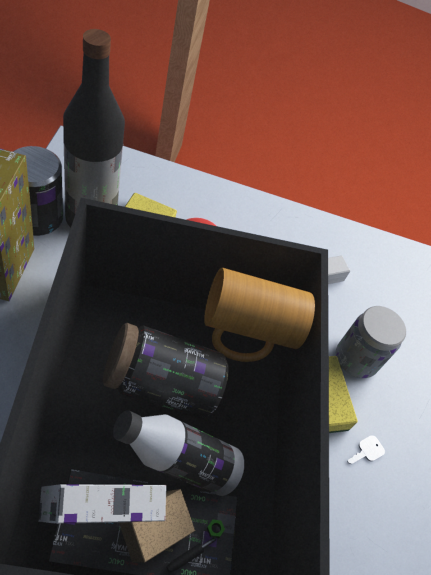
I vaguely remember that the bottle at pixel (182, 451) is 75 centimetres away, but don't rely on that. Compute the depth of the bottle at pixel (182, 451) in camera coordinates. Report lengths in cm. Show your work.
Real size: about 5.3 cm
Edge pixels: (168, 474), (188, 425)
Size in pixels = sqrt((188 - 168)^2 + (474 - 425)^2) = 53 px
Focal length: about 600 px
Depth = focal length * real size / size in pixels = 600 * 5.3 / 53 = 60.0 cm
